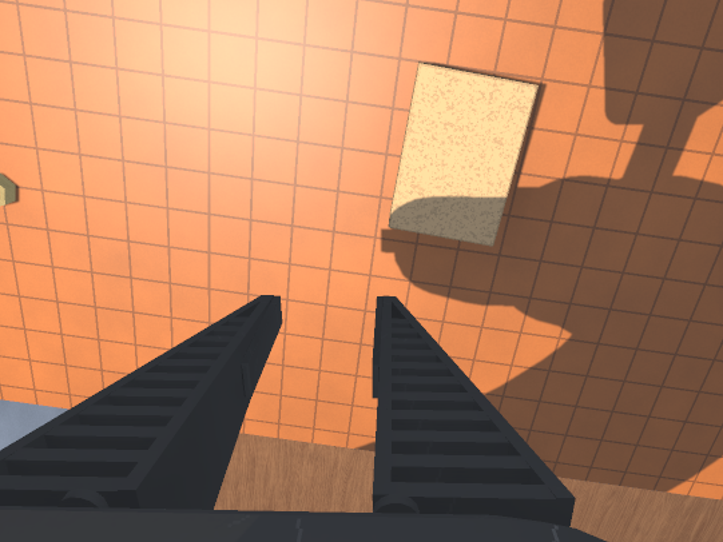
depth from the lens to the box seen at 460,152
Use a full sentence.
The box seen at 460,152 sits 18.6 centimetres from the camera.

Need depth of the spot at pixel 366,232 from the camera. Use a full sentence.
The distance between the lens and the spot at pixel 366,232 is 22.6 centimetres.

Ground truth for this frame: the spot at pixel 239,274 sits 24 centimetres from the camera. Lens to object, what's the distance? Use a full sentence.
The range from the camera to the spot at pixel 239,274 is 24 centimetres.

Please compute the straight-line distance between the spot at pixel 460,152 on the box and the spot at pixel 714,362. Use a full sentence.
The distance from the spot at pixel 460,152 on the box to the spot at pixel 714,362 is 16.5 centimetres.

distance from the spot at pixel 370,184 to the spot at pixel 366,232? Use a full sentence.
Measured in 3D, the distance from the spot at pixel 370,184 to the spot at pixel 366,232 is 2.2 centimetres.

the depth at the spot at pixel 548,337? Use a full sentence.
The z-distance from the camera to the spot at pixel 548,337 is 23.9 centimetres.

